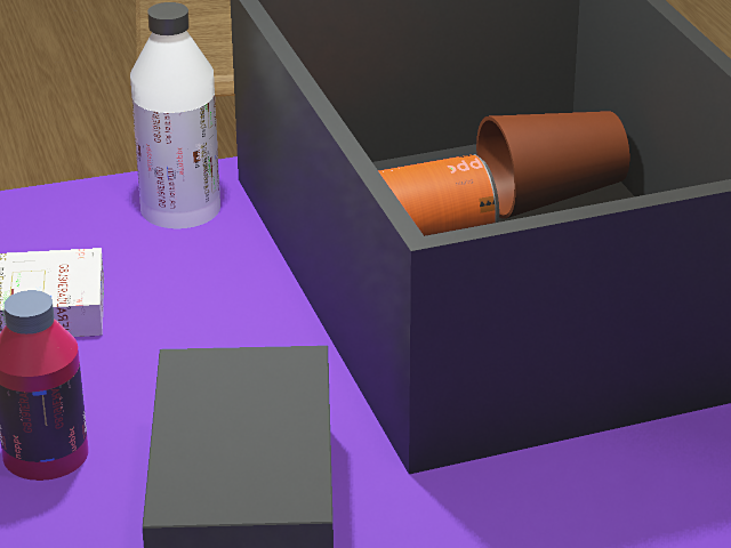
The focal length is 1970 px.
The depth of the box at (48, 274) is 141.9 centimetres.
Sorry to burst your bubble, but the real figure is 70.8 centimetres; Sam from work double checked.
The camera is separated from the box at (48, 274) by 70.8 centimetres.
